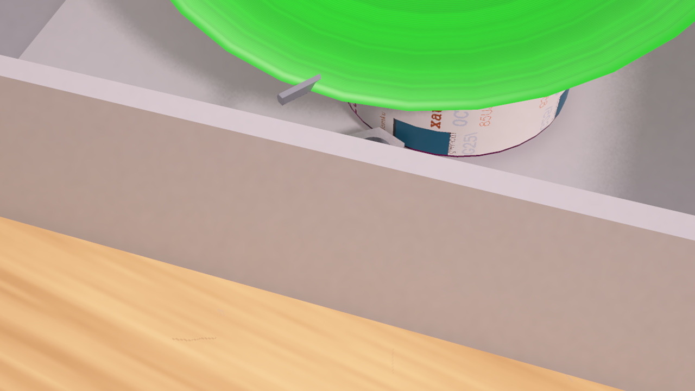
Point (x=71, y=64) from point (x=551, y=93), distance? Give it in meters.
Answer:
0.184
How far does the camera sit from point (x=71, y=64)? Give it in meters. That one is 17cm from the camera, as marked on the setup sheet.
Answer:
0.17
